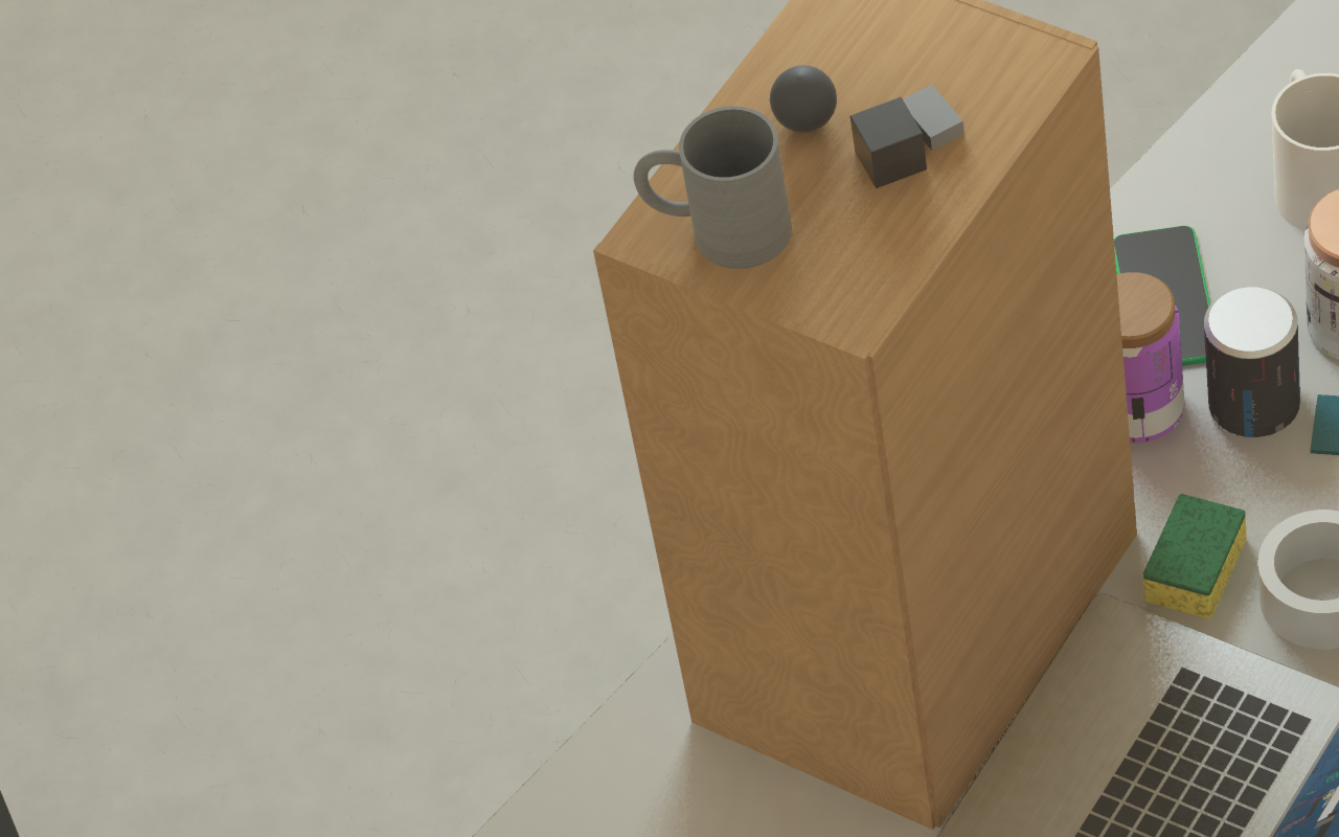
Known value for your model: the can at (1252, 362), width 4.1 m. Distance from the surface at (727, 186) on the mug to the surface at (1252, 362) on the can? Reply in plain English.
Roughly 0.71 m.
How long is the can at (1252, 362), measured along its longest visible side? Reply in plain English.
Estimated 0.13 m.
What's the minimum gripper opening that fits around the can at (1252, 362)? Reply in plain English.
About 0.07 m, going by the photo. Is 4.1 m a typo?
